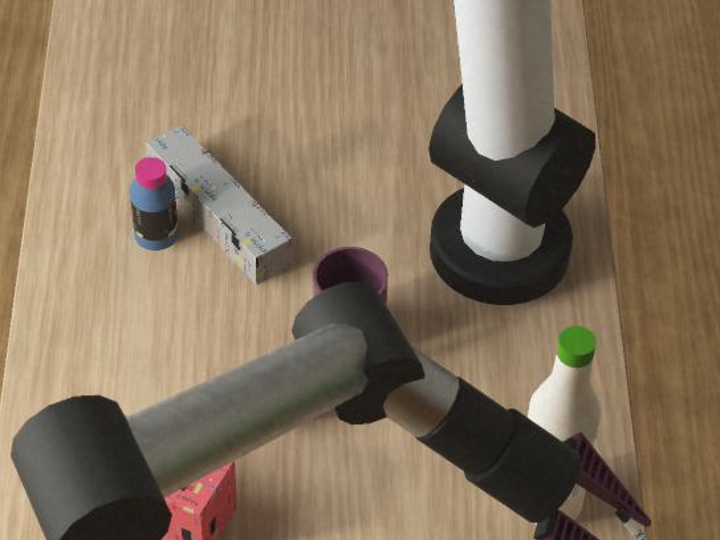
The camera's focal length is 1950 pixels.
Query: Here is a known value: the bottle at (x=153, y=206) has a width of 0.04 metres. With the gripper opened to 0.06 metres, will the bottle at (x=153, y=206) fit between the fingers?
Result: yes
